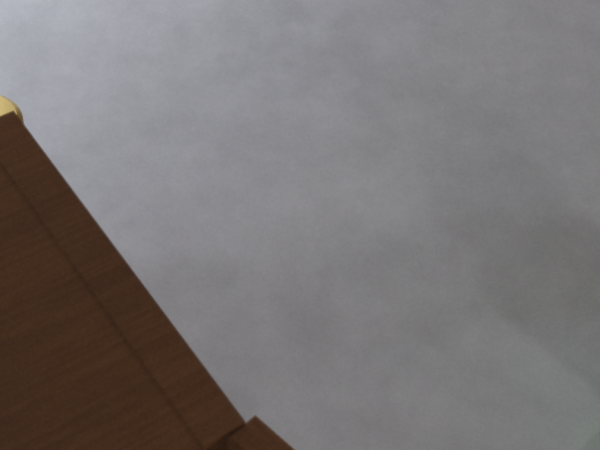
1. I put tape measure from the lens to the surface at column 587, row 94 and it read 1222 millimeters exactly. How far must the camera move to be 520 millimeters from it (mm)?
702
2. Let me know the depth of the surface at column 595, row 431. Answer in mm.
981
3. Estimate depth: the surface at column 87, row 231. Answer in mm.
511
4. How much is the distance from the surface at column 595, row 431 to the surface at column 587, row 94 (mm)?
376
